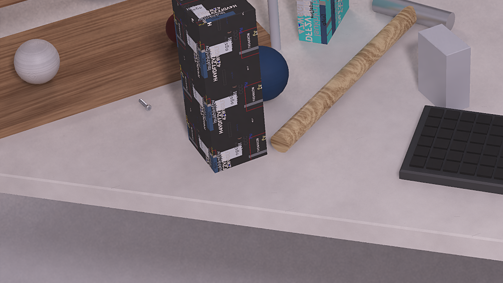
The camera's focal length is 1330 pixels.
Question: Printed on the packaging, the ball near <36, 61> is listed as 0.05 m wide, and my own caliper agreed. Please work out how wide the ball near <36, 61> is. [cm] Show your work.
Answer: Actual size ≈ 5.0 cm (as stated)
So the width is 5.0 cm.
